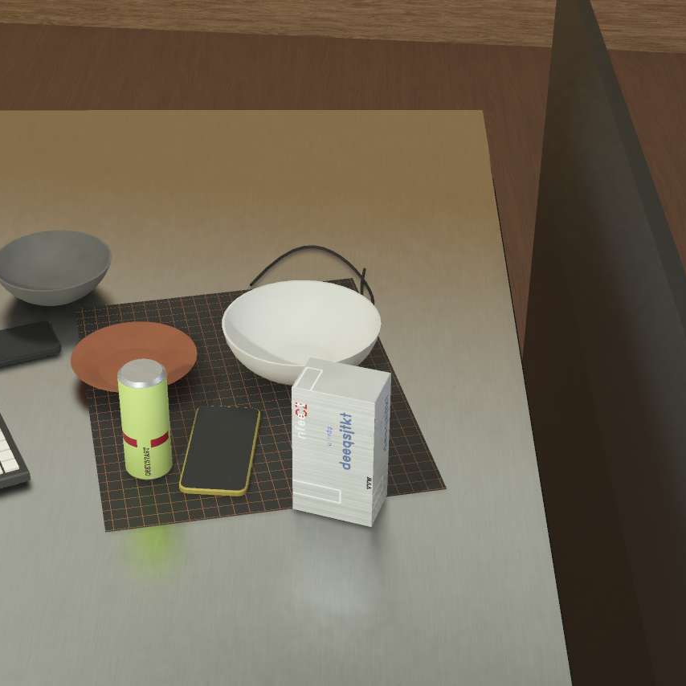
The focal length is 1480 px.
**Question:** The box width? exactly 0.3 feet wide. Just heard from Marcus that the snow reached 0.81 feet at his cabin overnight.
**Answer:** 0.3 feet

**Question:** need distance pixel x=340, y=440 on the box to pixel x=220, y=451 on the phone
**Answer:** 0.6 feet

